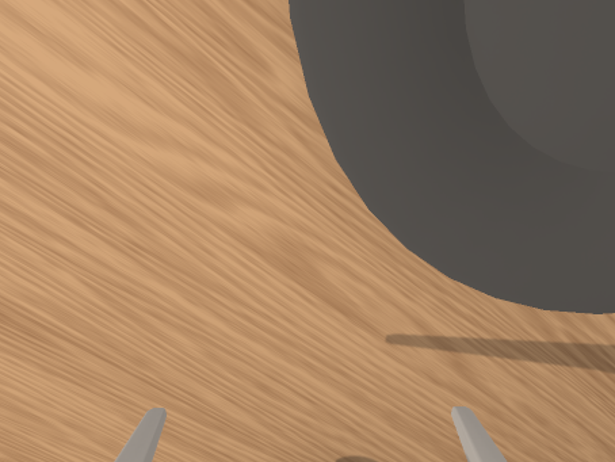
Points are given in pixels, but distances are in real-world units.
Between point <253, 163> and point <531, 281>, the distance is 9 cm.
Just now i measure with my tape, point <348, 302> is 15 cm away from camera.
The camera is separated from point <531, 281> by 13 cm.
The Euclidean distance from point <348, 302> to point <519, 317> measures 6 cm.
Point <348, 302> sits 15 cm from the camera.
